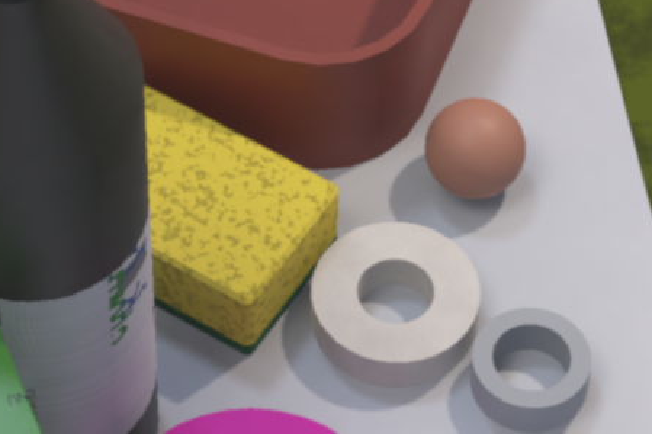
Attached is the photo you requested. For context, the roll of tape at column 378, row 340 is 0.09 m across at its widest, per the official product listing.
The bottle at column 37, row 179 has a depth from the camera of 1.68 m.
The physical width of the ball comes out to 0.05 m.
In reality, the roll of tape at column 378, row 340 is 0.09 m wide.
